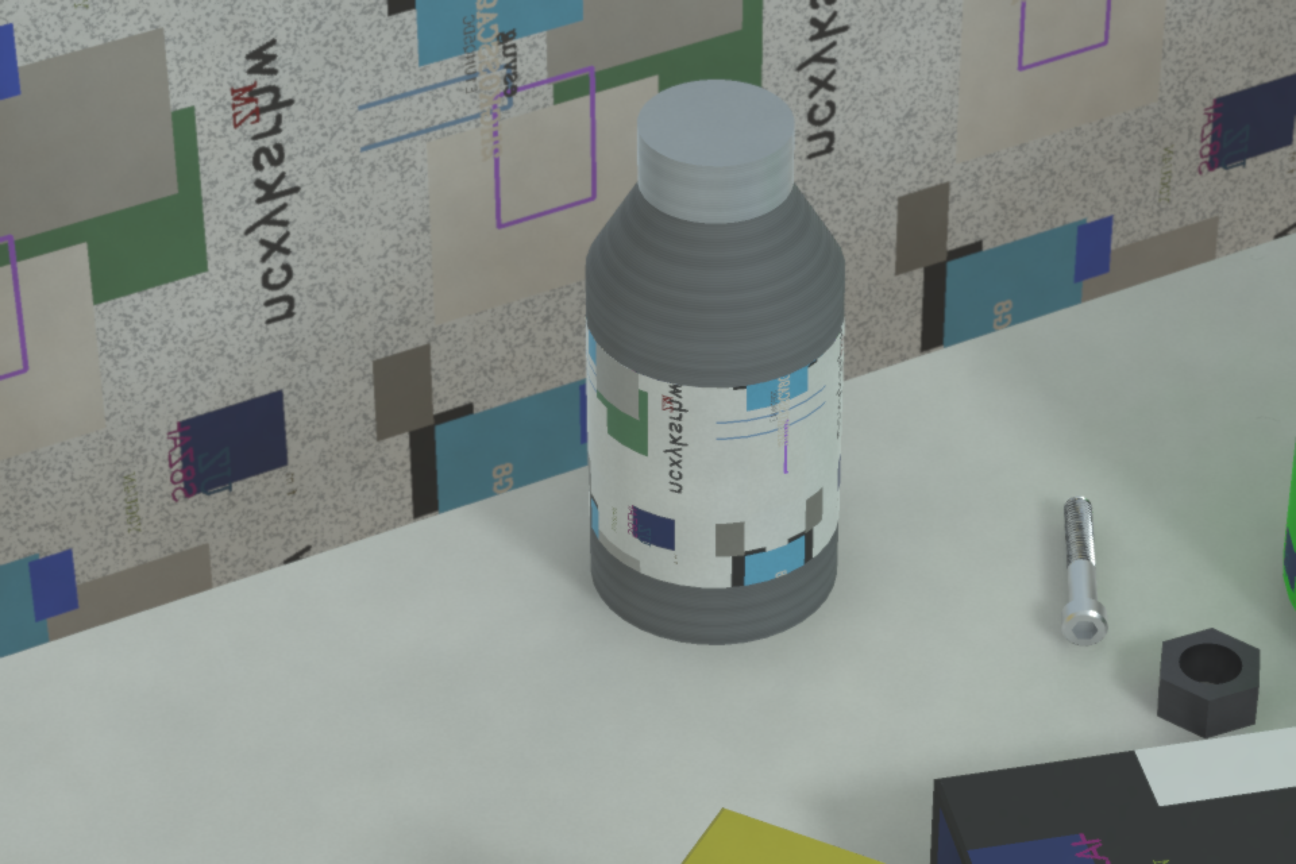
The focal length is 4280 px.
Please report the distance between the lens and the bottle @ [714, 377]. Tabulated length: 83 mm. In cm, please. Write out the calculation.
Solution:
Physical size ≈ 8.3 cm (given)
Edge pixels: (714, 80), (714, 644)
Size in pixels = 644 − 80 = 564 px
Depth = focal length × physical size / size in pixels = 4280 × 8.3 / 564 = 63.0 cm
